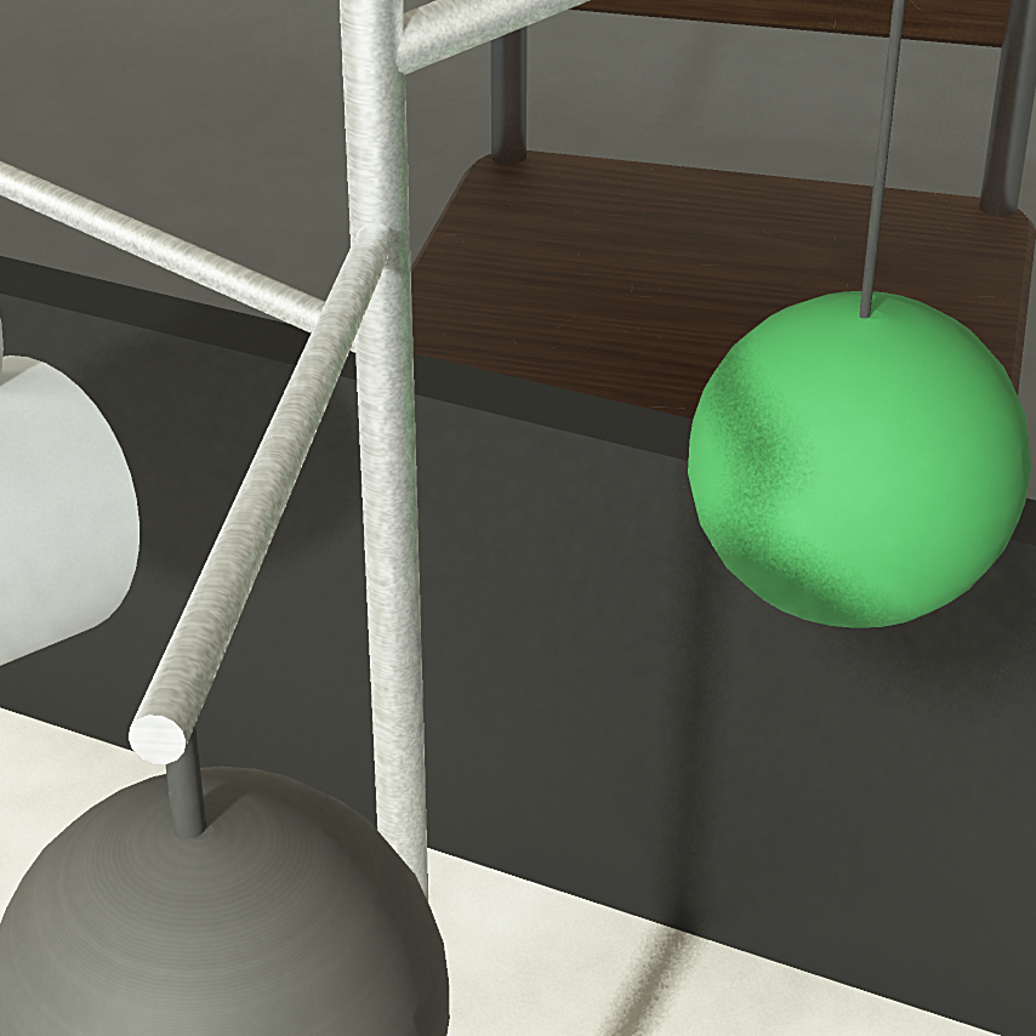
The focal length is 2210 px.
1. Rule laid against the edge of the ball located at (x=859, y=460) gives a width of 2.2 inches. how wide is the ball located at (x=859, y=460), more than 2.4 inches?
no
